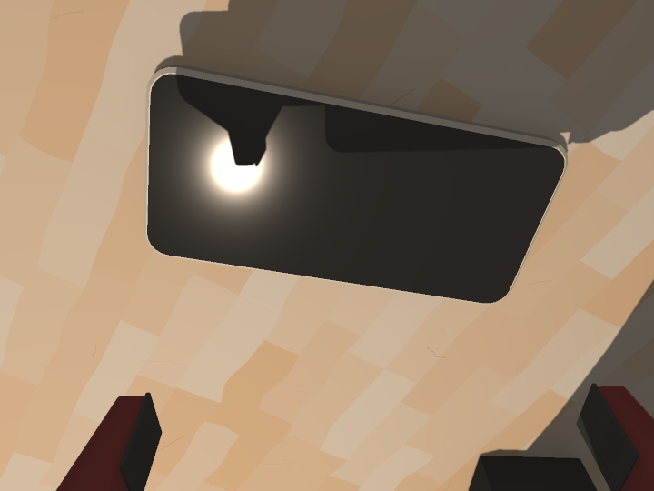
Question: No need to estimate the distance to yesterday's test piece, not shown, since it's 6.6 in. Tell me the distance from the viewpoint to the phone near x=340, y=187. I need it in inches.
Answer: 7.4 in

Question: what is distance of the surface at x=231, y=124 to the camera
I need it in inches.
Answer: 6.9 in

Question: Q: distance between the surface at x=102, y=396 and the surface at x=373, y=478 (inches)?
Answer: 6.1 in

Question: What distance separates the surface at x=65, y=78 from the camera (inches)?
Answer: 6.8 in

